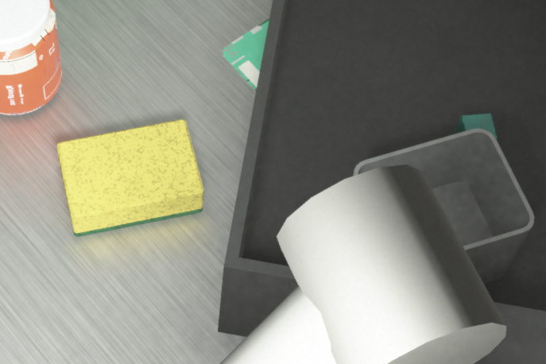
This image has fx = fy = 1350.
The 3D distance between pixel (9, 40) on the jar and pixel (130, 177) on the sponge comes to 140 mm.
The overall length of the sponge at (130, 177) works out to 103 mm.
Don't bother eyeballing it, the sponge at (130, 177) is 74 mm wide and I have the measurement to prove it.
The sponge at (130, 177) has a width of 74 mm.
